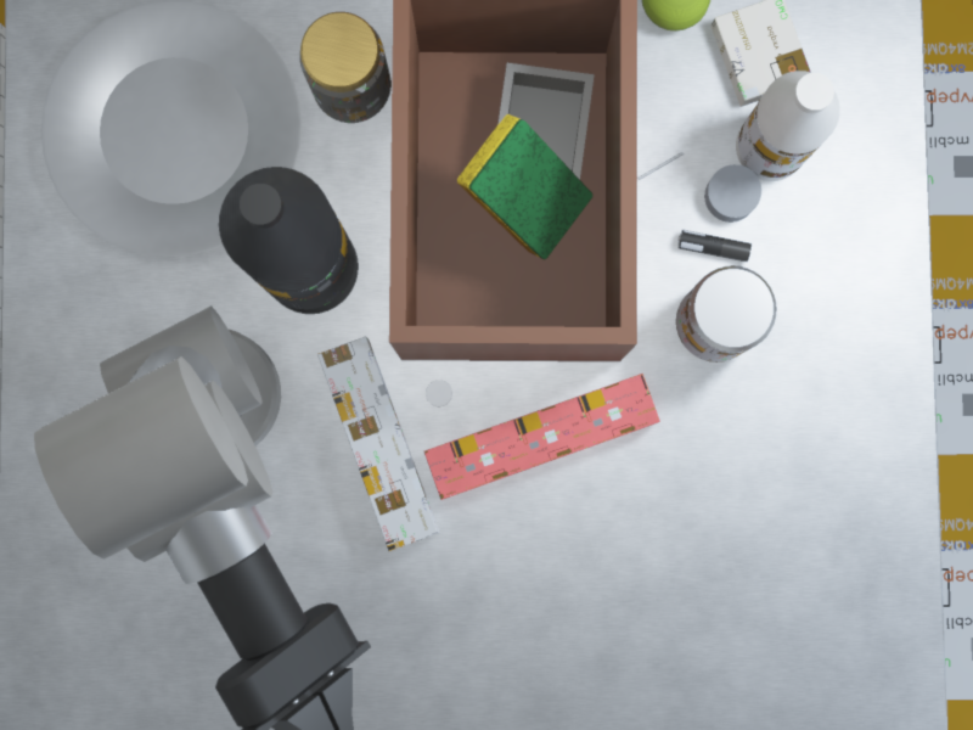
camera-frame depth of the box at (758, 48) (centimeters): 142
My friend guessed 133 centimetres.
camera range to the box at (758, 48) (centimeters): 142
